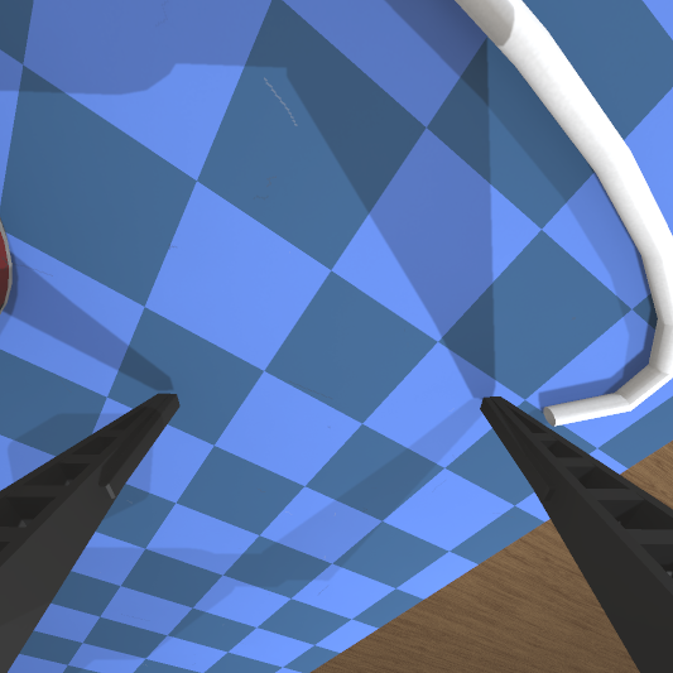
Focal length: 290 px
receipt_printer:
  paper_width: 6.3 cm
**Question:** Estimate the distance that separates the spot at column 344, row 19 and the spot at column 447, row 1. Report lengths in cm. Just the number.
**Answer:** 2.1

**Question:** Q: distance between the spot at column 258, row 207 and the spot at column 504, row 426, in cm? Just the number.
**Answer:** 9.3

